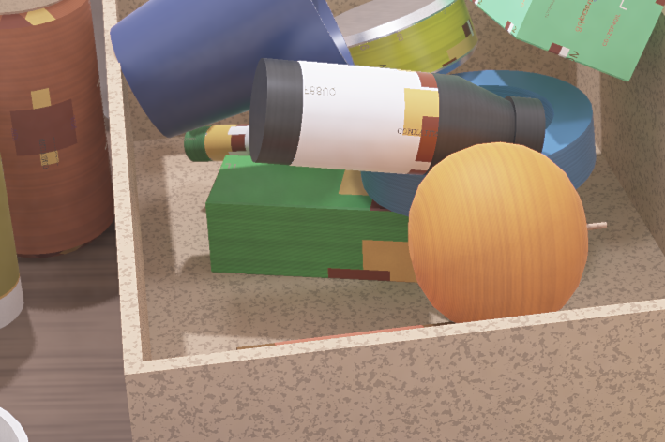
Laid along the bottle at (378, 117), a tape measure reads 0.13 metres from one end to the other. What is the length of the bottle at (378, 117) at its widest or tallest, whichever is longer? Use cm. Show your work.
Real size ≈ 13.0 cm (from the question)
Answer: 13.0 cm
